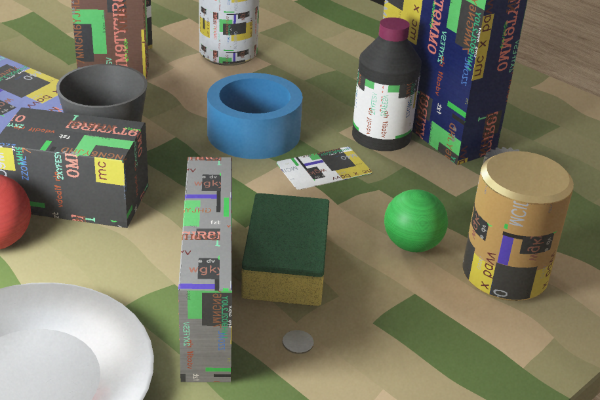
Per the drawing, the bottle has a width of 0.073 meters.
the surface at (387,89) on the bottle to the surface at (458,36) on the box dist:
0.102 meters
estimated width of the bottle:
0.073 meters
